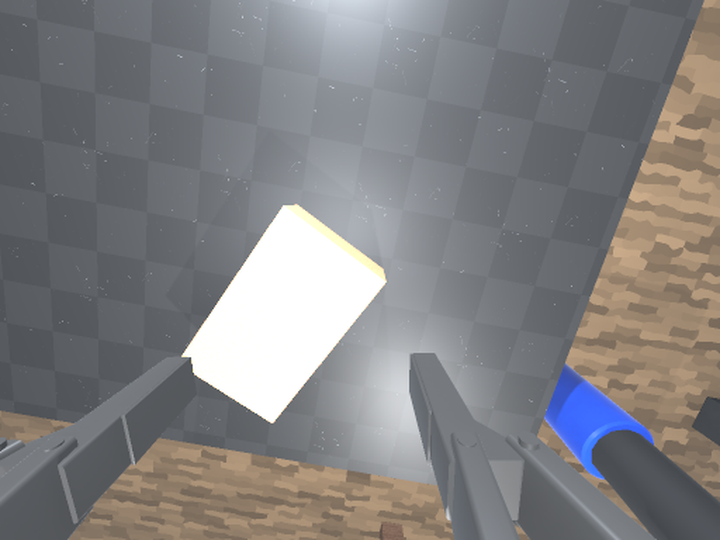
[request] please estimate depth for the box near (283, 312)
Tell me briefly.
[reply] About 298mm from the camera.
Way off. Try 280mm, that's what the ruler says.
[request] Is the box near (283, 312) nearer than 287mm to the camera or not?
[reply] yes
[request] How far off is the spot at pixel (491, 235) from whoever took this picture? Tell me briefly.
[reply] 316mm from the camera.
